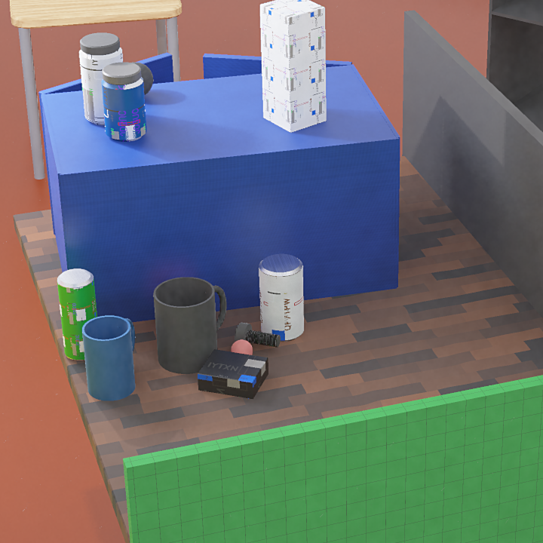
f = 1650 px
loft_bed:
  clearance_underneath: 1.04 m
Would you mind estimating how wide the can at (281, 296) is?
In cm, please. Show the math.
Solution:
Distance: about 249.6 cm
Edge pixels: (260, 298), (302, 297)
Span in the image = sqrt((302 - 260)^2 + (298 - 297)^2) = 42 px
True span = distance * span in the image / focal length = 249.6 * 42 / 1650 = 6.4 cm
